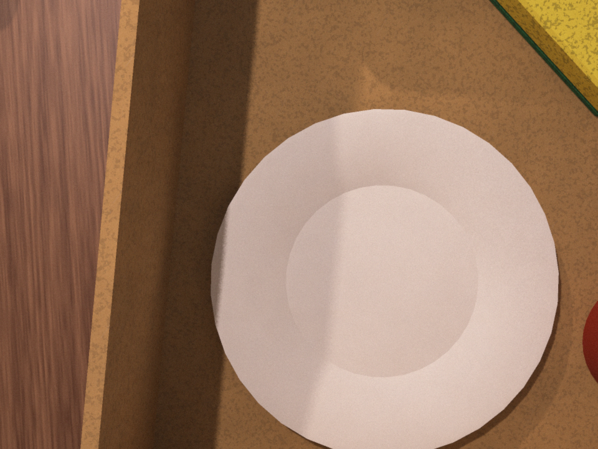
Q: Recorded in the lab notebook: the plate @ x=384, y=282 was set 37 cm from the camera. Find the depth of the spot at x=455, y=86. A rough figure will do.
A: 37 cm.
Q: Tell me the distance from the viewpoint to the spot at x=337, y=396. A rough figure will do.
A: 37 cm.
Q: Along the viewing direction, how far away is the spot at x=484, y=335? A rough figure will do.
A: 37 cm.
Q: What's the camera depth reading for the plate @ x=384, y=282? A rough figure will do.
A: 37 cm.
